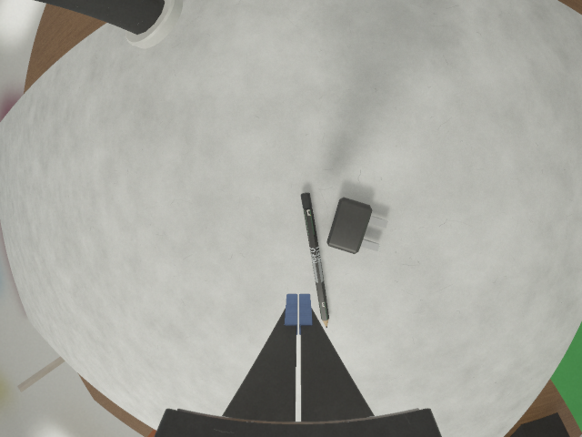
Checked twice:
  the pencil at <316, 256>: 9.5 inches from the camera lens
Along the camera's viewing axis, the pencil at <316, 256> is 9.5 inches out.
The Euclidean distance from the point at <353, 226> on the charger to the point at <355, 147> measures 2.8 inches.
